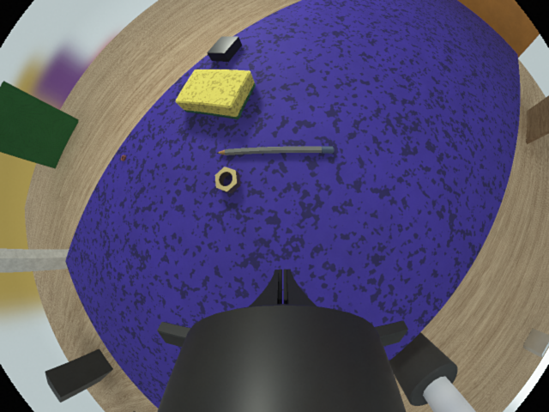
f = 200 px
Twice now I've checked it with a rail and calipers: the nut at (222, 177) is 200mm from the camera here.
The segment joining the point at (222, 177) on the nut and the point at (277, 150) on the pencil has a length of 63mm.
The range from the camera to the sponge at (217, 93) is 190mm.
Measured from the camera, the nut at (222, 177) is 200mm away.
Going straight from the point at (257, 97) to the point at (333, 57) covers 120mm.
